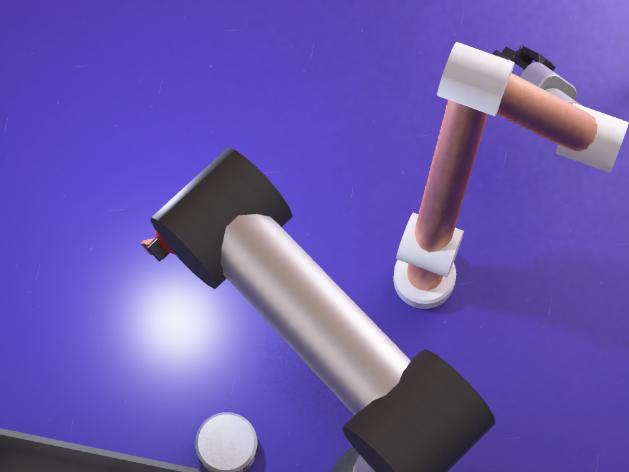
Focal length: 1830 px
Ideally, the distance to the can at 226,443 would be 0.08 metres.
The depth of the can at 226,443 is 2.5 metres.
